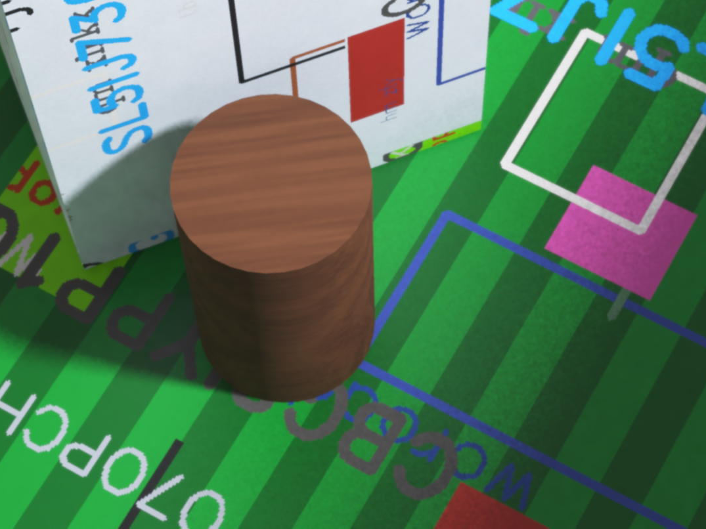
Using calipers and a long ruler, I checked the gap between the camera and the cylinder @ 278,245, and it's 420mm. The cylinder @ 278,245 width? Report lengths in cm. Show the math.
Distance from the camera = 42.0 cm, as given
Endpoints: (185, 267), (372, 228)
Size in the image = √((372 − 185)² + (267 − 228)²) = 191 px
Focal length ≈ 2120 px
Actual size = distance from the camera × size in the image ÷ focal length = 42.0 × 191 ÷ 2120 = 3.8 cm
